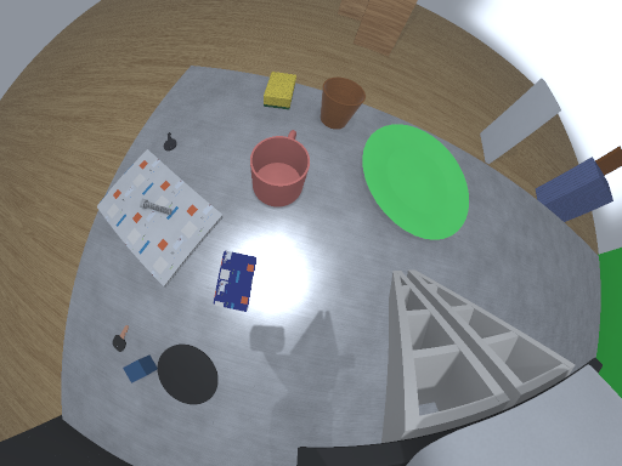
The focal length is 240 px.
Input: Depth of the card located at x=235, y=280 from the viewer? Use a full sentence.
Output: The distance between the lens and the card located at x=235, y=280 is 13.8 inches.
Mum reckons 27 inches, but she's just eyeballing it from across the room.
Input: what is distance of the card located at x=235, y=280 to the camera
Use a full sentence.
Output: The z-distance from the camera to the card located at x=235, y=280 is 13.8 inches.
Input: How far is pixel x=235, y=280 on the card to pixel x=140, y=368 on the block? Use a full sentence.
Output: A string stretched from pixel x=235, y=280 on the card to pixel x=140, y=368 on the block would measure 8.1 inches.
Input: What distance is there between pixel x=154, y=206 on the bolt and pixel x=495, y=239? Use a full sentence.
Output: A string stretched from pixel x=154, y=206 on the bolt to pixel x=495, y=239 would measure 27.8 inches.
